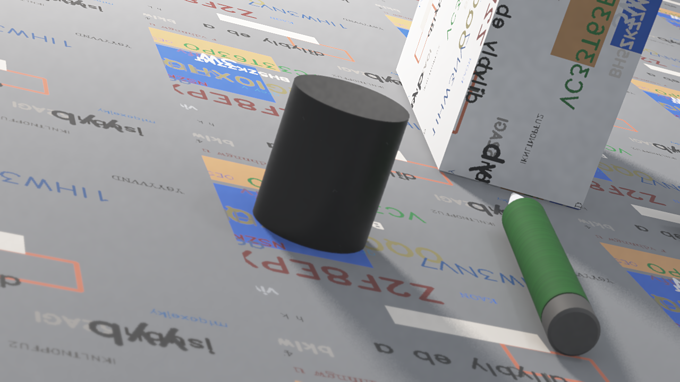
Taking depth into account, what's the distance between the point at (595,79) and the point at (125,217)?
Around 0.223 meters, point to point.

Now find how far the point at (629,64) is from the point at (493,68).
That's roughly 0.054 meters.

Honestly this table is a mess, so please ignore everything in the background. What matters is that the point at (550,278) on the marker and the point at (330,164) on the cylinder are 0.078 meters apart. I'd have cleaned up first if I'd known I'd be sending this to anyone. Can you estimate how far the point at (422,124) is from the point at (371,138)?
It comes to 0.185 meters.

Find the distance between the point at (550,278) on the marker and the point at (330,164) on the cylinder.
I'll go with the given 0.078 meters.

